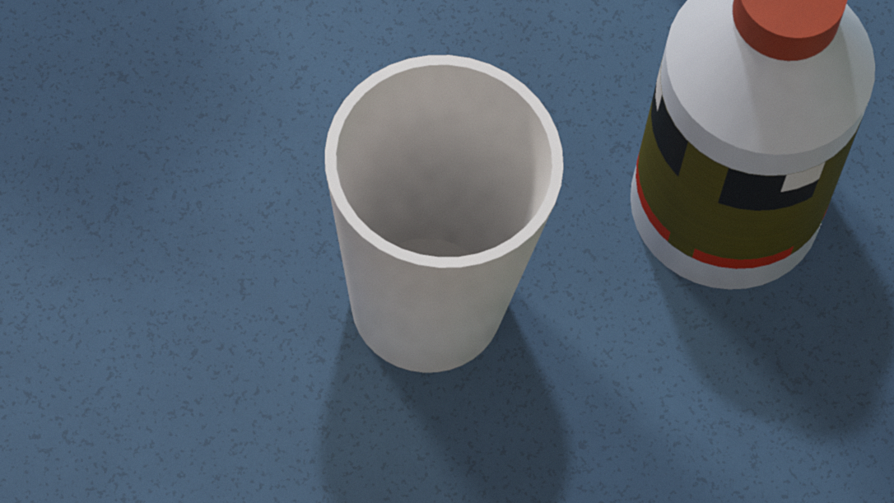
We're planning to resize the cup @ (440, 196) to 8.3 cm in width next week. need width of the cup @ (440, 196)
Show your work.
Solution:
Depth ≈ 82.4 cm
Endpoints: (336, 231), (559, 190)
Apparent span = √((559 - 336)² + (231 - 190)²) = 227 px
Focal length ≈ 3000 px
Real span = depth × apparent span / focal length = 82.4 × 227 / 3000 = 6.2 cm
